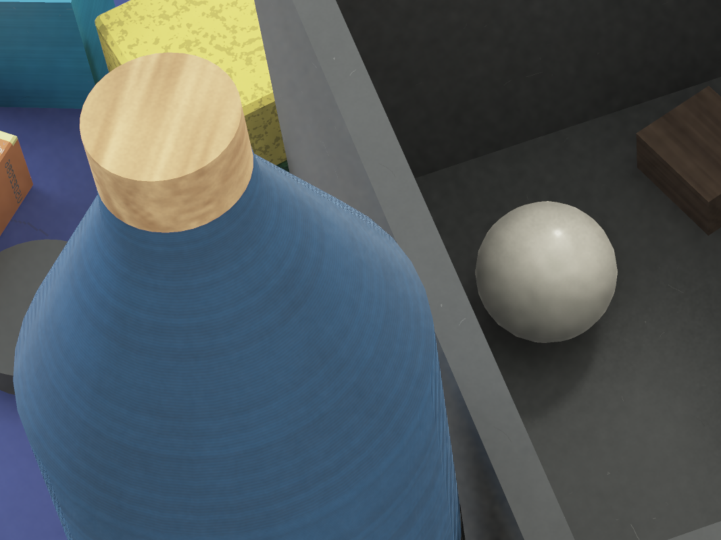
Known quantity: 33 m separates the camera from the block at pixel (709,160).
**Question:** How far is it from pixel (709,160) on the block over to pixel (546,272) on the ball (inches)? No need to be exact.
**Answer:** About 3 inches.

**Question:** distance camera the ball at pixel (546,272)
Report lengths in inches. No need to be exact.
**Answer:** About 31 inches.

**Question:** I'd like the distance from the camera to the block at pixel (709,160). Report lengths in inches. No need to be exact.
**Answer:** 33 m can't be right. It looks like about 33 inches.

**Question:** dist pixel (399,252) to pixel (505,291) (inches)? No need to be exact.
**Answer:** About 9 inches.

